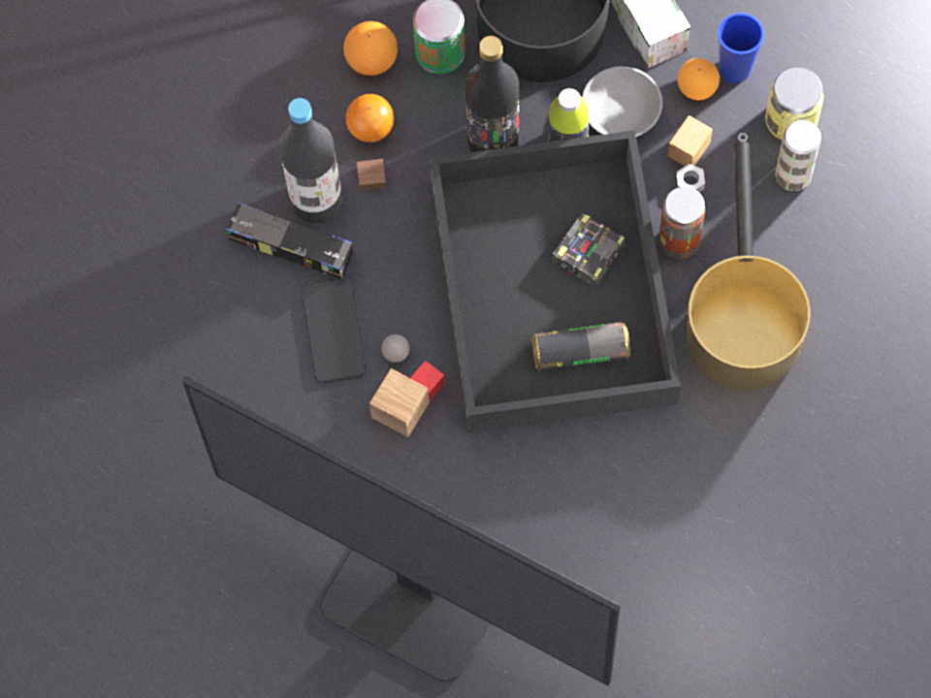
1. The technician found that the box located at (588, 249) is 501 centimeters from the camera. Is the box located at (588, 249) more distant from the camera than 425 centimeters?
Yes
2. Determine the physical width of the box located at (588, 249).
10 centimeters
